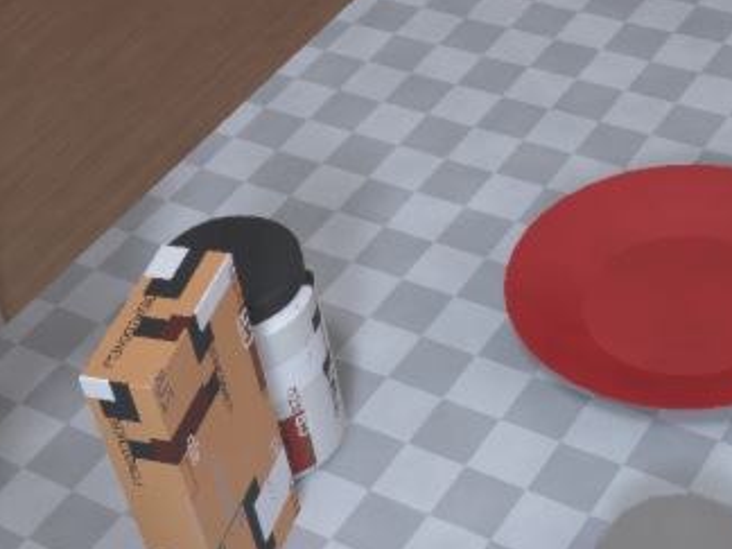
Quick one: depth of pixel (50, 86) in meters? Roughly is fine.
Pixel (50, 86) has a depth from the camera of 2.84 metres.
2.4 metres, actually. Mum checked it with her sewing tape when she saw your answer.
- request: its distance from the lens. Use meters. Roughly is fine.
Seen from the camera, pixel (50, 86) lies at a depth of 2.4 metres.
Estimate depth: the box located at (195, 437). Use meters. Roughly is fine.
The box located at (195, 437) has a depth from the camera of 0.6 metres.
